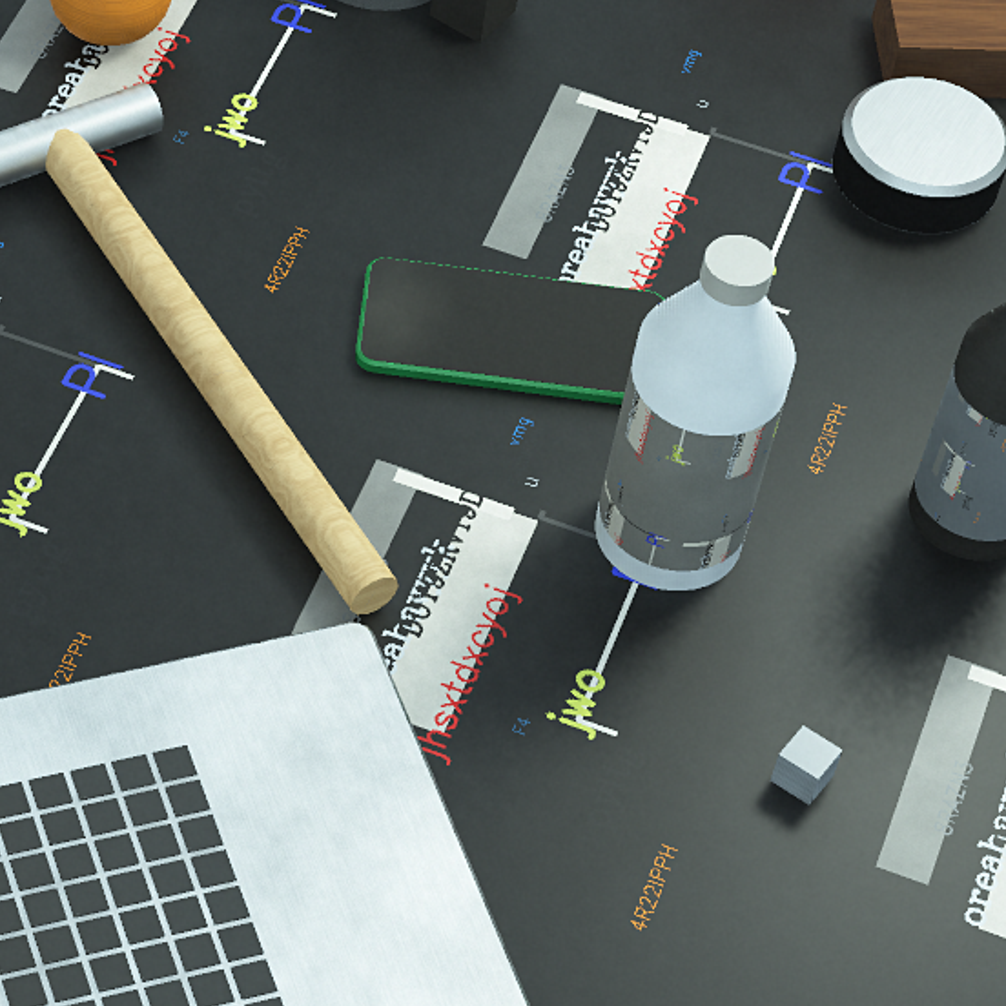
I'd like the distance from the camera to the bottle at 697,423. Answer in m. Depth: 1.53 meters.
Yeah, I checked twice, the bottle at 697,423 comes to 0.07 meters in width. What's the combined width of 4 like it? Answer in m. Going by the figure you gave, it's 0.28 meters.
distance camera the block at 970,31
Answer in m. 1.87 meters from the camera.
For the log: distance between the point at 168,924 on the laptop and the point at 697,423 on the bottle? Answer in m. 0.33 meters
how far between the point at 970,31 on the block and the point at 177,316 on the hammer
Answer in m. Straight line: 0.48 meters.
